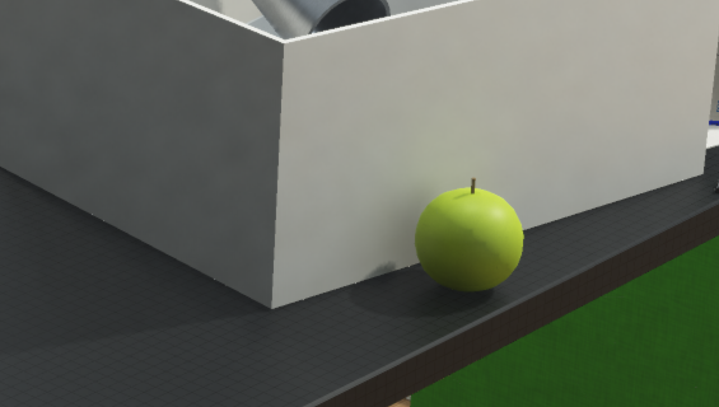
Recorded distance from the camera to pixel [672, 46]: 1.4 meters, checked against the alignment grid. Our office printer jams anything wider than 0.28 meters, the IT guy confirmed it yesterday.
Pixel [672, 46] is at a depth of 1.4 meters.
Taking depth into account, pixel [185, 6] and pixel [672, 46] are 0.3 meters apart.
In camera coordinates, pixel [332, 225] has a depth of 1.3 meters.
